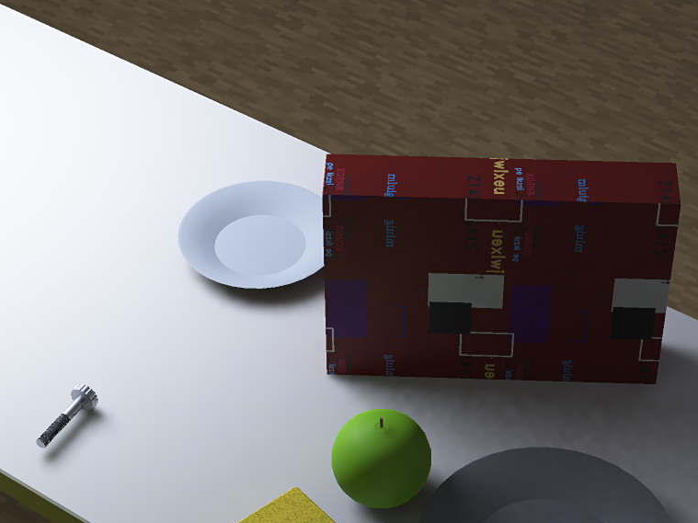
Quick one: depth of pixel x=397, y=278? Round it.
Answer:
About 1.6 m.
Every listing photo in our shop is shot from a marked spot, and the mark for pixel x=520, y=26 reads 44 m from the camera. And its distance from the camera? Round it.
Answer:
It looks closer to 3.4 m, so I'd double-check that 44 m.
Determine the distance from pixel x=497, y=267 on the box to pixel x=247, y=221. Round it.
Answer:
About 0.3 m.
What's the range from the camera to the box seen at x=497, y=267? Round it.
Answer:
About 1.6 m.
